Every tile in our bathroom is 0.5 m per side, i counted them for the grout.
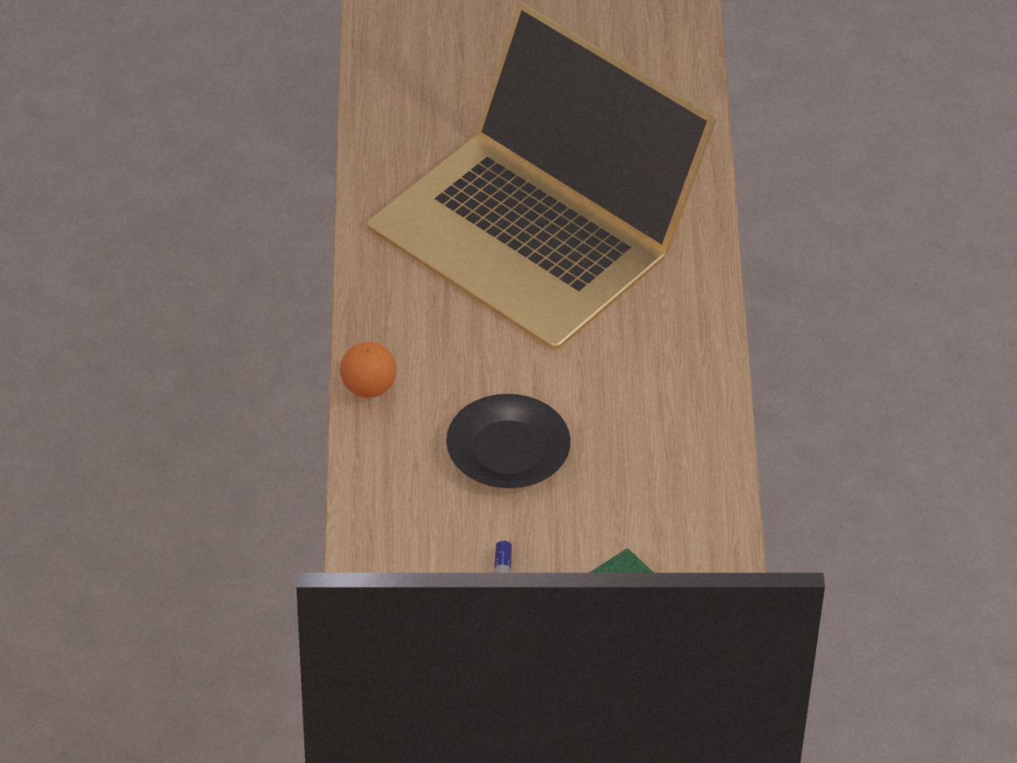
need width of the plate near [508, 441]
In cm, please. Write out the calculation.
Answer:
Depth ~ 441.0 cm
Endpoints: (446, 440), (569, 440)
Apparent size = 569 - 446 = 123 px
Focal length ~ 3390 px
True size = depth * apparent size / focal length = 441.0 * 123 / 3390 = 16.0 cm
